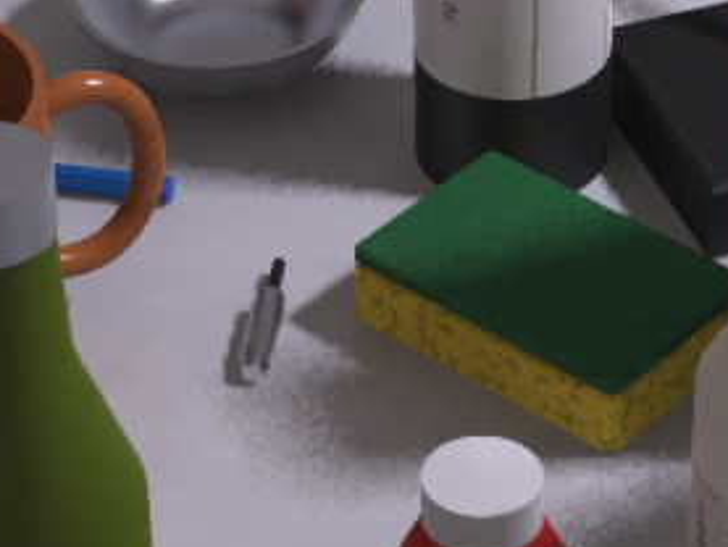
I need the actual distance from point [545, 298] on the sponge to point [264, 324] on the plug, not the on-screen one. About 8.4 cm apart.
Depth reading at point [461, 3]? 114.8 cm from the camera.
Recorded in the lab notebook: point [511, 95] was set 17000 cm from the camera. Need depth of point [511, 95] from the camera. About 116.3 cm, going by the photo. Is 17000 cm a typo?
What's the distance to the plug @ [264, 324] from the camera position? Roughly 113.1 cm from the viewpoint.
